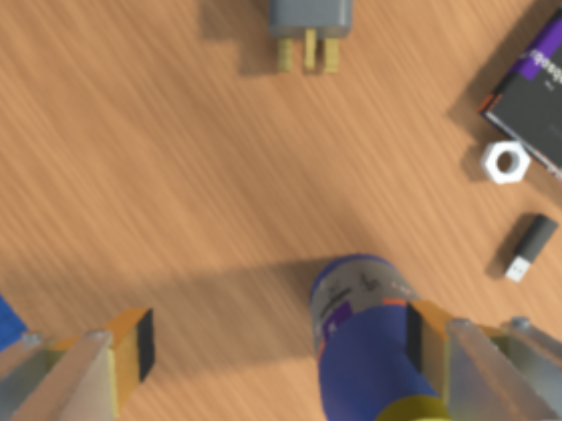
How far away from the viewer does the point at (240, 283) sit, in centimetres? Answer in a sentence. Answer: In camera coordinates, the point at (240, 283) has a depth of 28.2 centimeters.
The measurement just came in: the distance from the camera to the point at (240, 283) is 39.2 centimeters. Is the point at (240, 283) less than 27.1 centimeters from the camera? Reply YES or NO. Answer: NO.
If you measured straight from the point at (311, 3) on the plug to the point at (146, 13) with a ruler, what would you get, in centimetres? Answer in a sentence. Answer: The segment joining the point at (311, 3) on the plug and the point at (146, 13) has a length of 12 centimeters.
